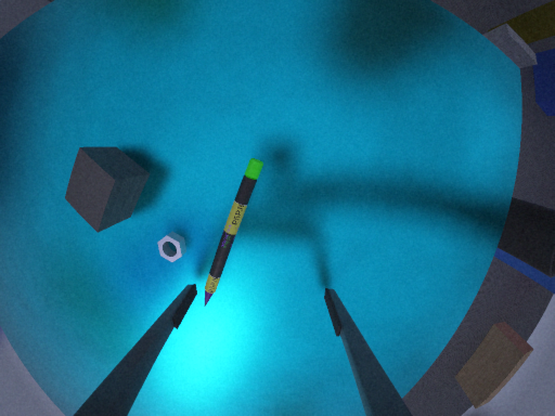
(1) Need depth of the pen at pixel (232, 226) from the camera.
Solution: about 0.126 m
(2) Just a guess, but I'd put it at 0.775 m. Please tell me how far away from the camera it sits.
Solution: about 0.126 m
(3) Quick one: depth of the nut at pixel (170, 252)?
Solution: about 0.135 m
